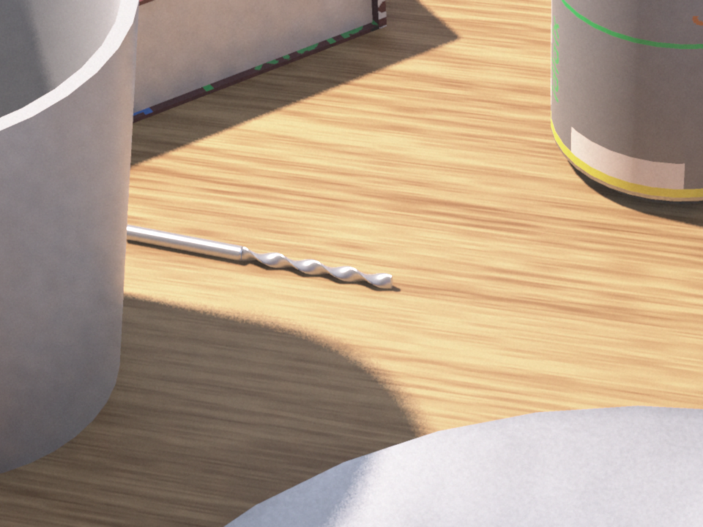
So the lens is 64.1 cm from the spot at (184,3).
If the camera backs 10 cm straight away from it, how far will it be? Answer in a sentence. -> That comes to 74.1 cm.
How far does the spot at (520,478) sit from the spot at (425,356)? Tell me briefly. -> Straight line: 6.3 cm.
